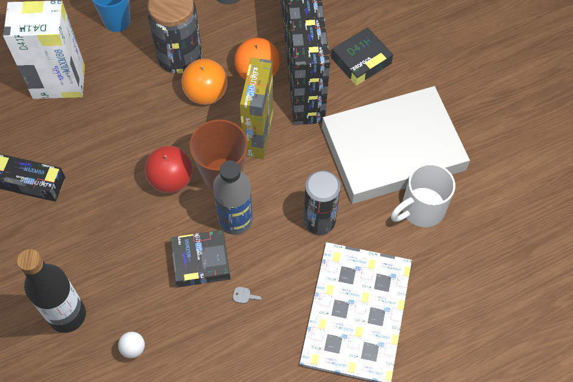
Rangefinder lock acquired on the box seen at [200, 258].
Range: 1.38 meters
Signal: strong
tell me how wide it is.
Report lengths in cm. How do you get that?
Depth ~ 138.0 cm, as given
Edges: (173, 262), (226, 254)
Size in the image = sqrt((226 - 173)**2 + (262 - 254)**2) = 54 px
Focal length ~ 880 px
Physical size = depth * size in the image / focal length = 138.0 * 54 / 880 = 8.5 cm
